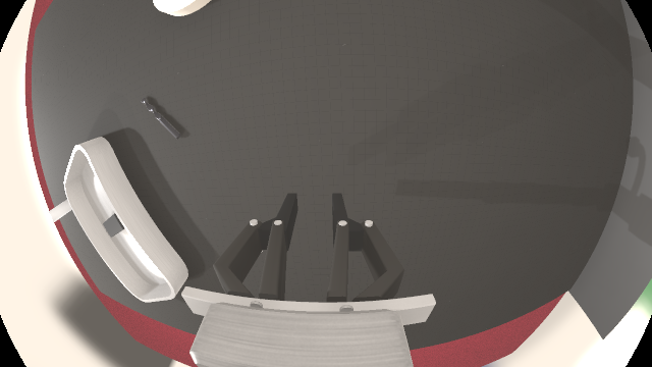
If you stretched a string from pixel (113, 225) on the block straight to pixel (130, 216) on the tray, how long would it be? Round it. 8 centimeters.
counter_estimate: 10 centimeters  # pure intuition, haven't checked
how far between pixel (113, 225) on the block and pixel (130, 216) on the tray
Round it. 8 centimeters.
